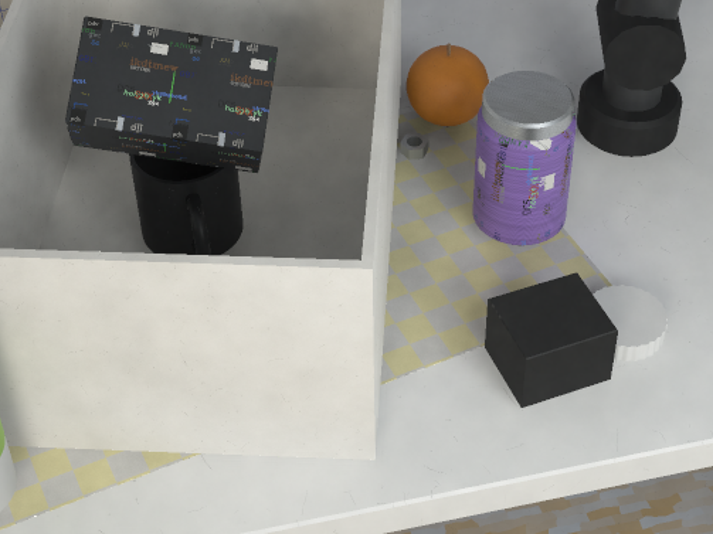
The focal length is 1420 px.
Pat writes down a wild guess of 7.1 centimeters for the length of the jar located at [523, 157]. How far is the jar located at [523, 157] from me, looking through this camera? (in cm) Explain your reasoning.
Real size ≈ 12.6 cm
Edge pixels: (515, 244), (531, 71)
Size in the image = √((531 − 515)² + (244 − 71)²) = 174 px
Distance from the camera = focal length × real size ÷ size in the image = 1420 × 12.6 ÷ 174 = 102.8 cm
